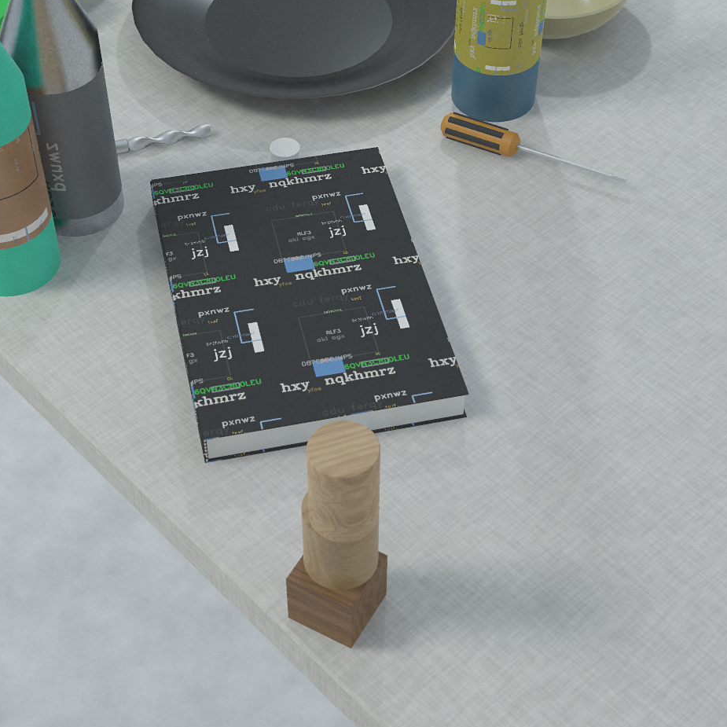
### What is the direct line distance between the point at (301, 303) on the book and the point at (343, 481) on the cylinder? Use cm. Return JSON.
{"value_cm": 24.1}

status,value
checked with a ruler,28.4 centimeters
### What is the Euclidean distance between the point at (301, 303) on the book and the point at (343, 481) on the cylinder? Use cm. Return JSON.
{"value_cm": 28.4}

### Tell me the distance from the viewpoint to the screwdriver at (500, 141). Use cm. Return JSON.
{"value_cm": 115.7}

